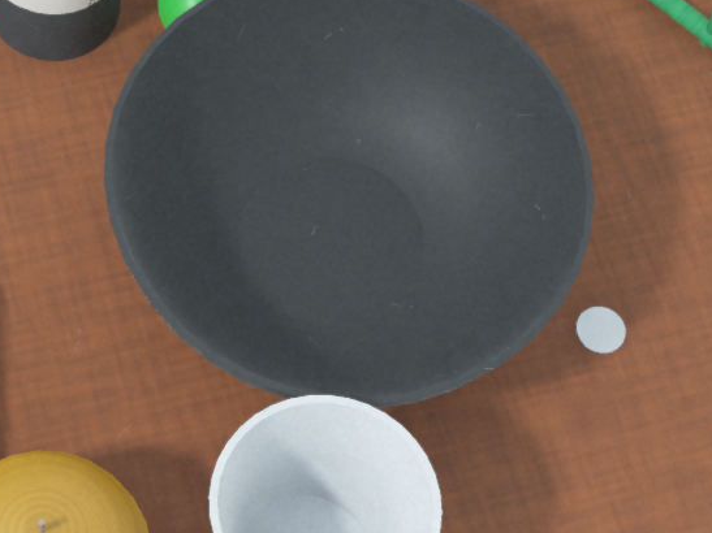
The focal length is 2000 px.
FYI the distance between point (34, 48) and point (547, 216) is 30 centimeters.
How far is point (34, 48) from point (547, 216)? 30 centimeters
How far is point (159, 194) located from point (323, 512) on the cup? about 19 centimeters
